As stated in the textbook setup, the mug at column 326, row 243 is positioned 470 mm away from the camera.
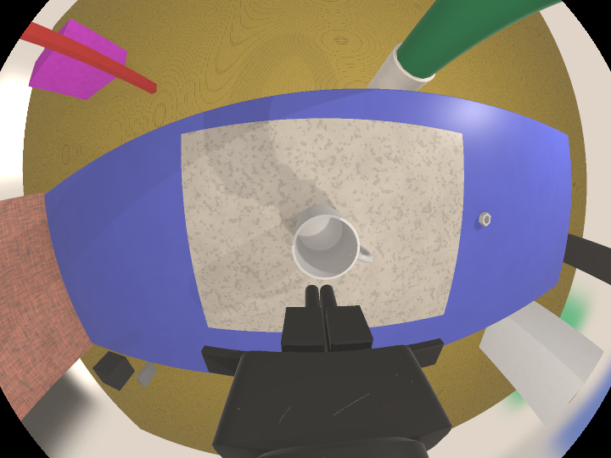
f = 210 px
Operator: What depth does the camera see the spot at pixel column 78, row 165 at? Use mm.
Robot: 1518 mm
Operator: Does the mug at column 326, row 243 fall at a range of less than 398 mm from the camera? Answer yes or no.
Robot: no
